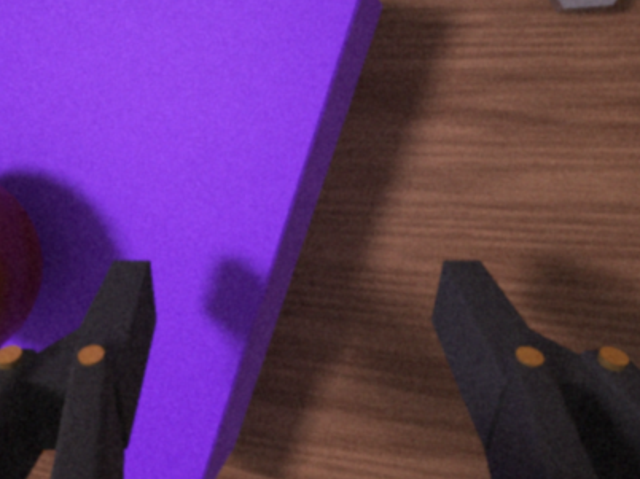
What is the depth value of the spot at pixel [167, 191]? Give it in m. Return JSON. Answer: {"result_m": 0.154}
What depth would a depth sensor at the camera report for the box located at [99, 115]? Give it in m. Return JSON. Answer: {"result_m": 0.153}
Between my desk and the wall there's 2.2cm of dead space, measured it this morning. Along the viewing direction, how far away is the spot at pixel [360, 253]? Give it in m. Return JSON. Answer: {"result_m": 0.193}
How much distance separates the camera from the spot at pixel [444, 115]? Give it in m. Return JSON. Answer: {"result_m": 0.177}
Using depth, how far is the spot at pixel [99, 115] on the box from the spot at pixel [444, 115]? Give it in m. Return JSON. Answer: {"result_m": 0.103}
